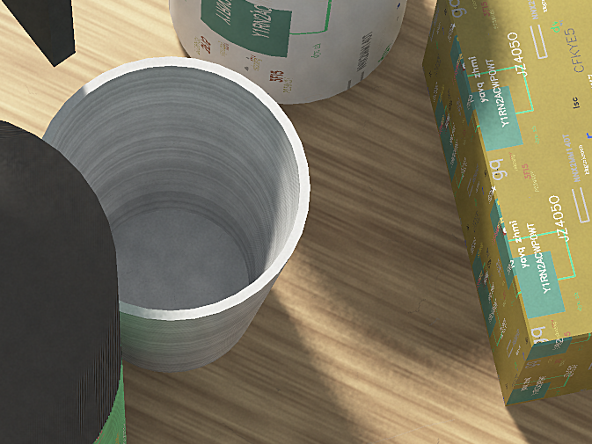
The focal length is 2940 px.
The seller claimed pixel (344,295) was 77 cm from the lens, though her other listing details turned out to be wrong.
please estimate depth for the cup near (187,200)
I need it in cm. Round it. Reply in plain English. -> Relative to the camera, the cup near (187,200) sits at a depth of 98 cm.
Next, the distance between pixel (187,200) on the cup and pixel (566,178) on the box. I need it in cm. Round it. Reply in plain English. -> Going straight from pixel (187,200) on the cup to pixel (566,178) on the box covers 13 cm.
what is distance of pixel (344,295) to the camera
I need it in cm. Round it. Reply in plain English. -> Along the camera's viewing axis, pixel (344,295) is 99 cm out.
